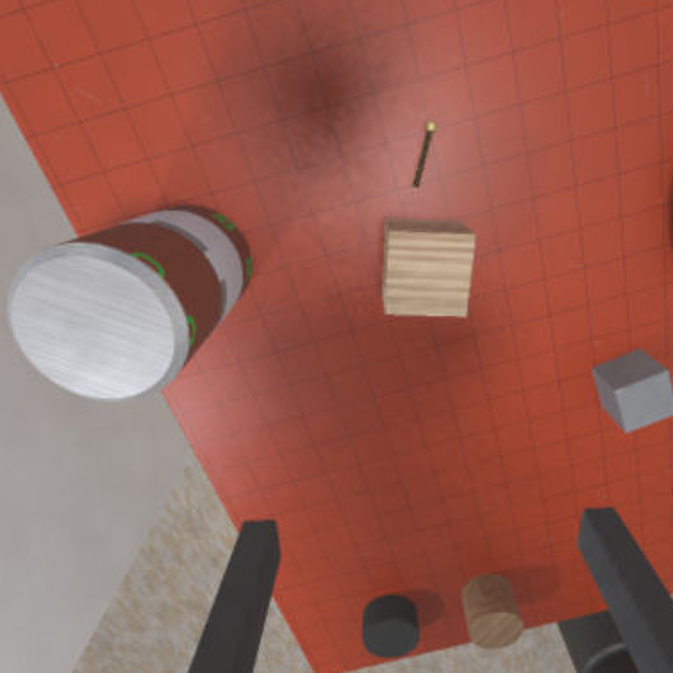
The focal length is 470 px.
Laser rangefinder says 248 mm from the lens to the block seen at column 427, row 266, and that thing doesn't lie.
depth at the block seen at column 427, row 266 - 248 mm.
